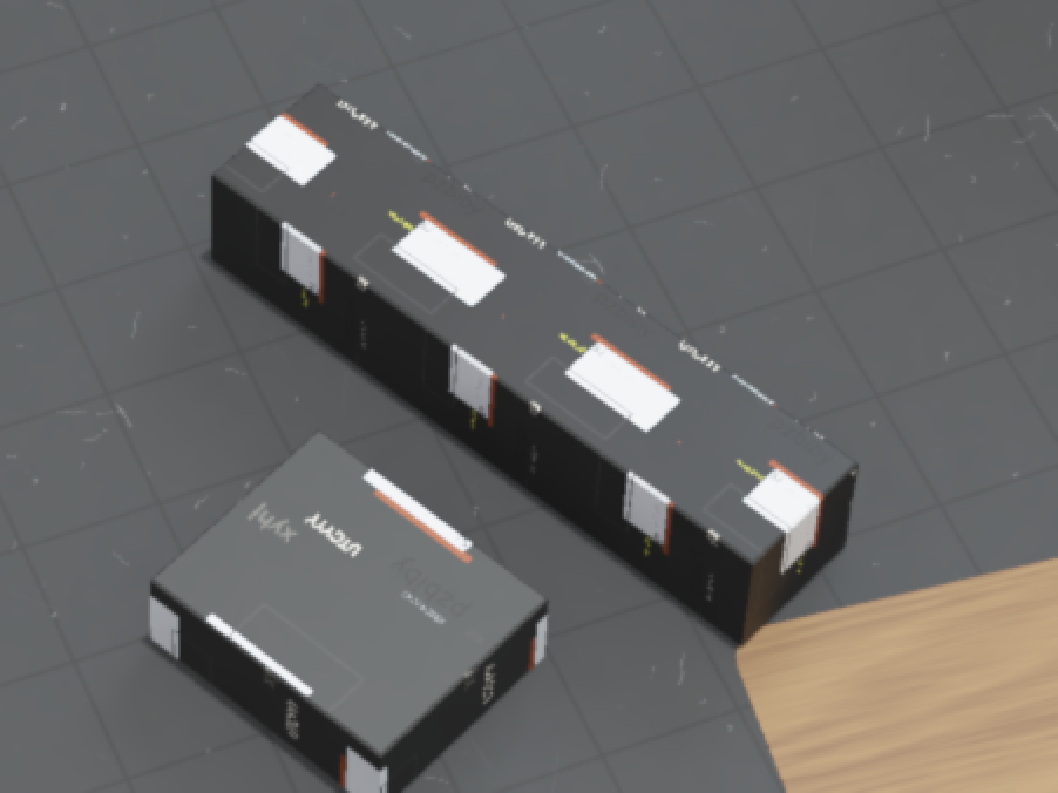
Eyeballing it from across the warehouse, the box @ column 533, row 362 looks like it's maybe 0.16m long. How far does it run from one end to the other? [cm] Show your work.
Depth ≈ 156.6 cm
Edges: (242, 149), (819, 569)
Size in the image = √((819 - 242)² + (569 - 149)²) = 714 px
Focal length ≈ 5470 px
Real size = depth × size in the image / focal length = 156.6 × 714 / 5470 = 20.4 cm
